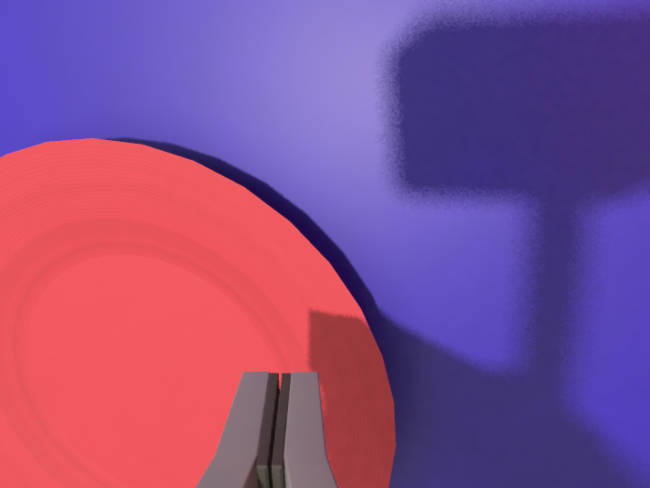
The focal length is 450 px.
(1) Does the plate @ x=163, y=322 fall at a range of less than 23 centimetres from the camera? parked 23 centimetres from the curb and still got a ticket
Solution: Yes
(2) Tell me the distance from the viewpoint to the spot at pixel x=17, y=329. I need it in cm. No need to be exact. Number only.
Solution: 19
